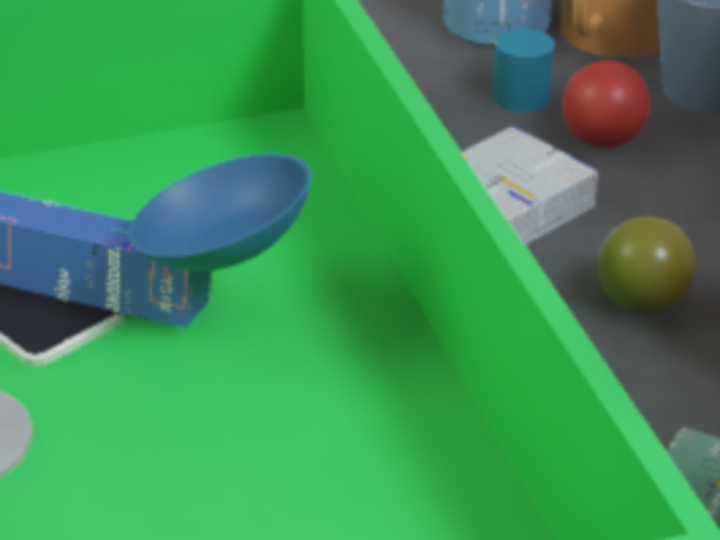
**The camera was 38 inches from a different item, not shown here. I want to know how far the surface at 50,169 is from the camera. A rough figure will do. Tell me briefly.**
About 48 inches from the camera.

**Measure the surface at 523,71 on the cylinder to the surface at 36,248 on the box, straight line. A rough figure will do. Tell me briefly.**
Straight line: 15 inches.

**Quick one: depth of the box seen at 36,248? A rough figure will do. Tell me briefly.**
About 43 inches.

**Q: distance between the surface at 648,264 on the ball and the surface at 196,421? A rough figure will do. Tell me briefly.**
That's roughly 11 inches.

